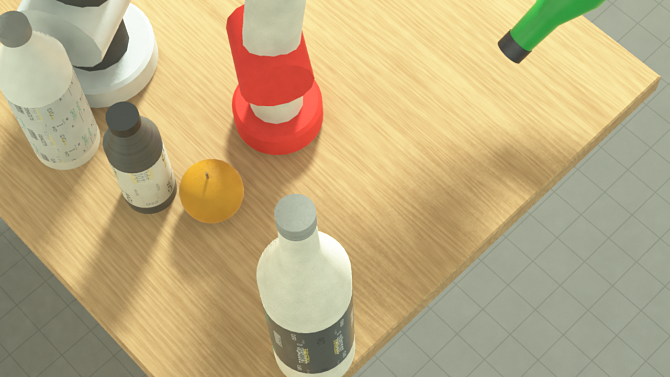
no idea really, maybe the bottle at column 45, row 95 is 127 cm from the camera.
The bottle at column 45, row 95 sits 111 cm from the camera.
